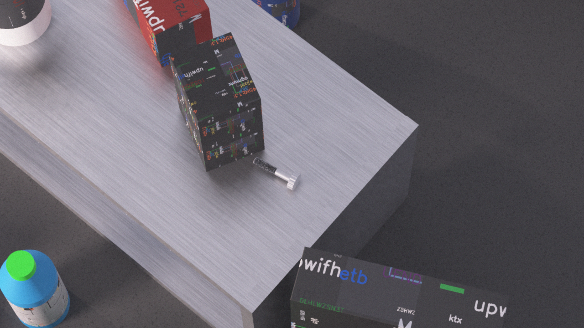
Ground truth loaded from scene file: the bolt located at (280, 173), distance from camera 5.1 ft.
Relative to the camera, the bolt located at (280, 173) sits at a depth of 5.1 ft.
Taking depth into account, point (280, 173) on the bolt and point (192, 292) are 0.8 ft apart.
